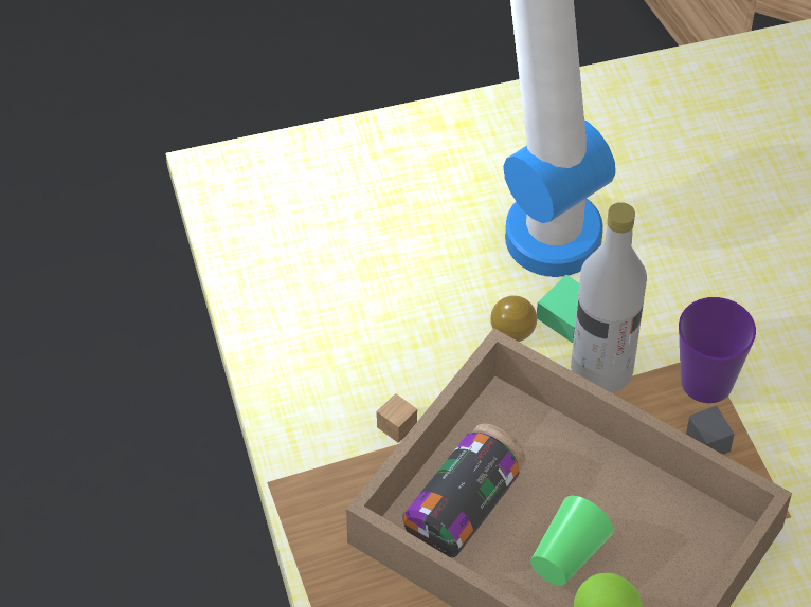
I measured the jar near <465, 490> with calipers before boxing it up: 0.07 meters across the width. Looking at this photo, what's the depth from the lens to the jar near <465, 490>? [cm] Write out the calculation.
True size: about 7.0 cm (as stated)
Edges: (439, 468), (492, 509)
Size in the image = sqrt((492 - 439)^2 + (509 - 468)^2) = 67 px
Focal length: about 2220 px
Distance = focal length * true size / size in the image = 2220 * 7.0 / 67 = 231.9 cm
